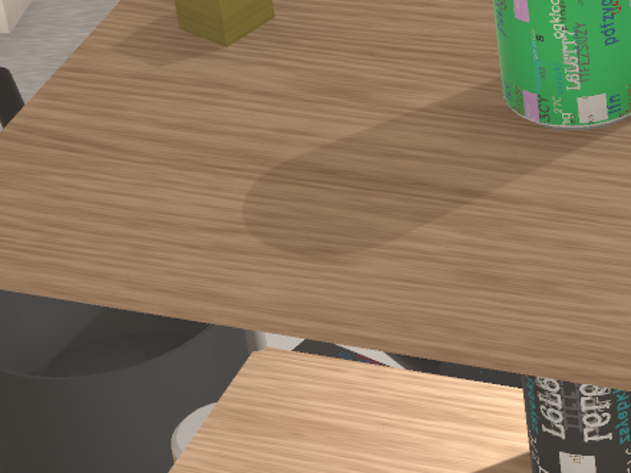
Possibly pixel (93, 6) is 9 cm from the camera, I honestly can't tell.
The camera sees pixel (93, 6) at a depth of 404 cm.
